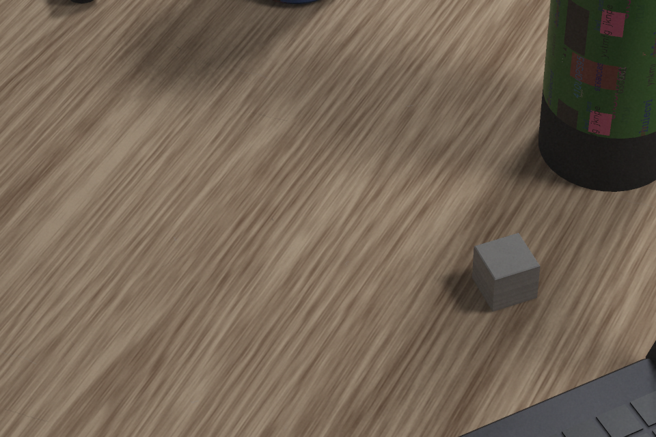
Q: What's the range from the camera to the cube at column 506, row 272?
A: 847 millimeters
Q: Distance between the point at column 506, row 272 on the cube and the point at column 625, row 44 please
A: 129 millimeters
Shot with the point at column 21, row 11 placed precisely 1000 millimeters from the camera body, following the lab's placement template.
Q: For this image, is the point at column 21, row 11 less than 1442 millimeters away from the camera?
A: yes
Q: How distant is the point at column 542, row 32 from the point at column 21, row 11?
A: 308 millimeters
